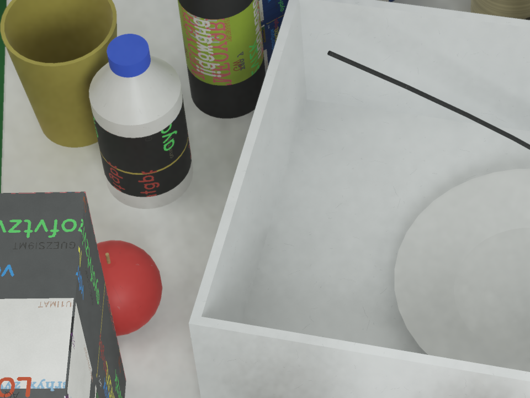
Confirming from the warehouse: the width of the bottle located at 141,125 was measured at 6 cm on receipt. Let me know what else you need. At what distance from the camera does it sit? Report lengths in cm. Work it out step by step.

Real size = 6.0 cm (from the question)
Opposite edges: (96, 129), (184, 112)
Size in pixels = sqrt((184 - 96)^2 + (129 - 112)^2) = 90 px
Focal length: about 2110 px
Distance from the camera = focal length * real size / size in pixels = 2110 * 6.0 / 90 = 140.7 cm
